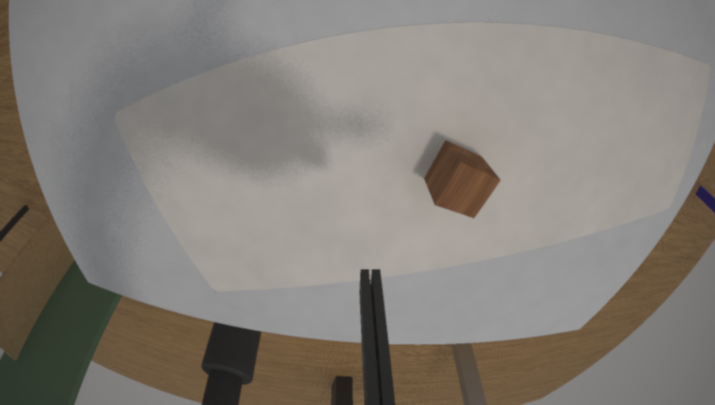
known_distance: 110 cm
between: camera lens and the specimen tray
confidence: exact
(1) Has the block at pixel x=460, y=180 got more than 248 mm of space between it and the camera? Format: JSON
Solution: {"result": false}
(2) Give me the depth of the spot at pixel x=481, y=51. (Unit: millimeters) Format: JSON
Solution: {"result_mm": 143}
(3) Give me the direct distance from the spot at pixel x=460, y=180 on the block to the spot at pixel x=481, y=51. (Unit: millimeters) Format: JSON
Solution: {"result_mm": 80}
